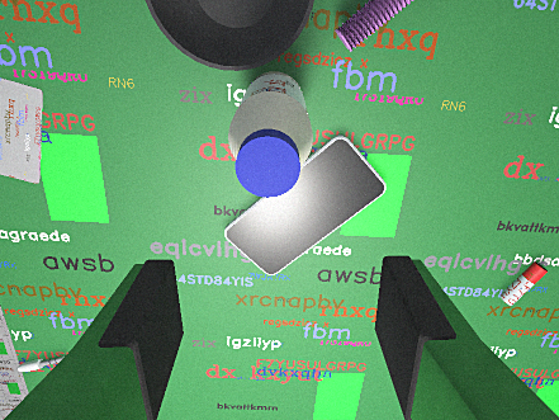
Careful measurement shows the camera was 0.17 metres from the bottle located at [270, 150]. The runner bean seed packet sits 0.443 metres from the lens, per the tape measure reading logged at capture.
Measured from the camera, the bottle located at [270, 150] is 0.17 metres away.
